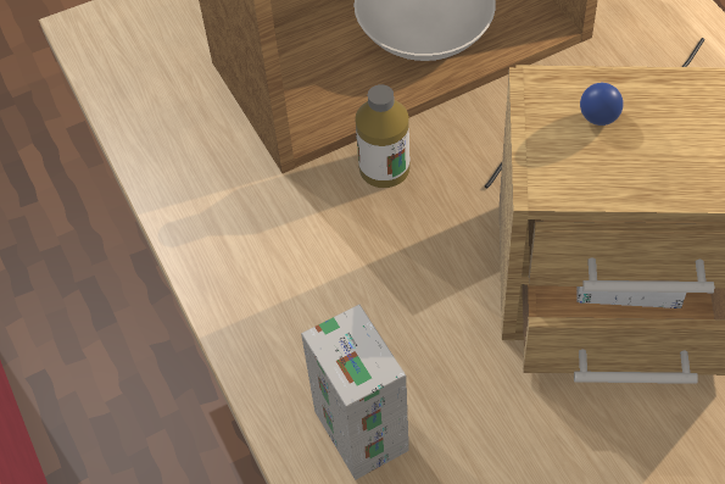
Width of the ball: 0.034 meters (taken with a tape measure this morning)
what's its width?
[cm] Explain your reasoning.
Actual size = 3.4 cm (given)
So the width is 3.4 cm.
